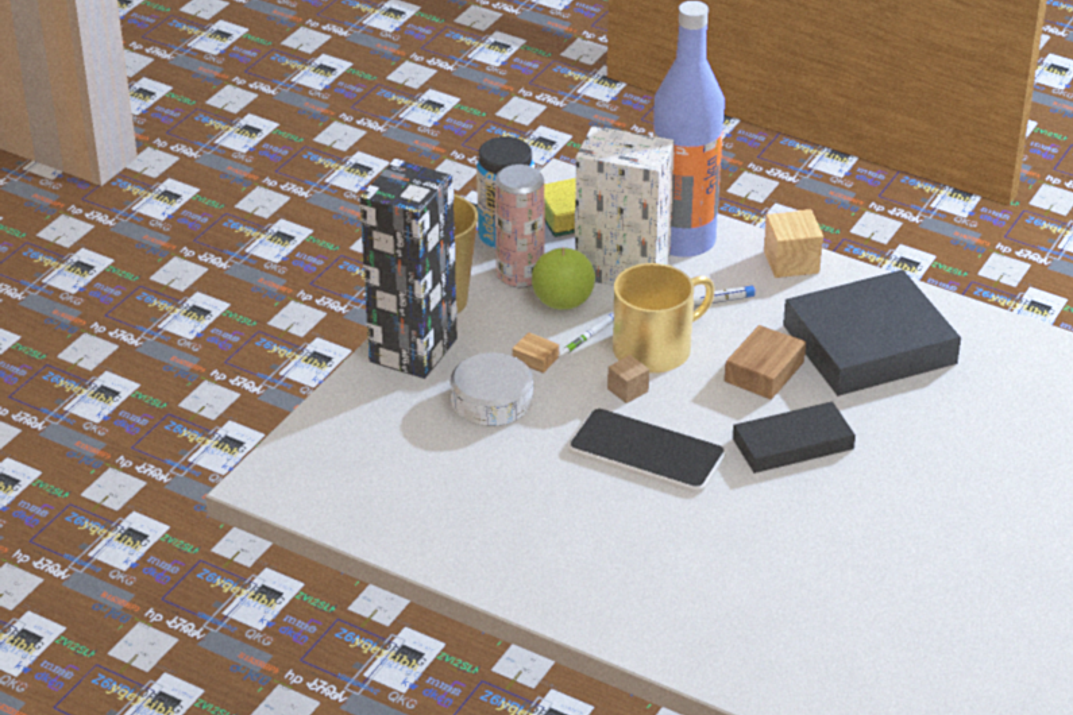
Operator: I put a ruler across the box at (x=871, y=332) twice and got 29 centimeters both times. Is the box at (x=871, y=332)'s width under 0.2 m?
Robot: nope
